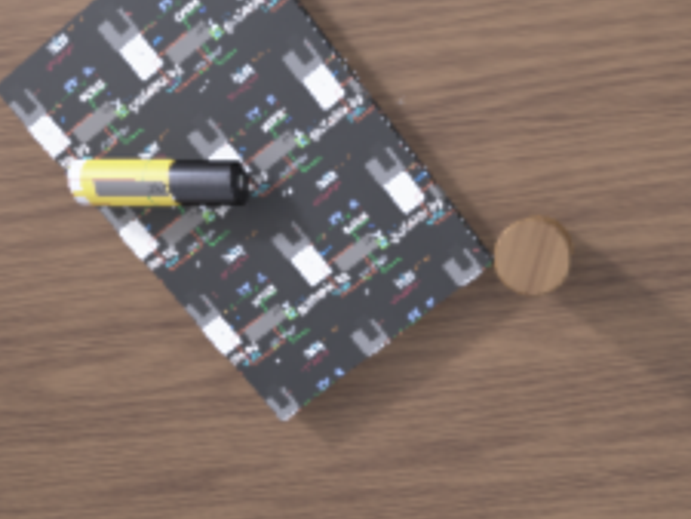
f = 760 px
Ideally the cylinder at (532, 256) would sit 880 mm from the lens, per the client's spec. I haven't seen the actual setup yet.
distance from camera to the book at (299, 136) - 353 mm
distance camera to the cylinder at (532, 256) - 280 mm
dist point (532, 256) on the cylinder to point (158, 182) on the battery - 158 mm
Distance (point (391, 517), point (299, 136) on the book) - 181 mm
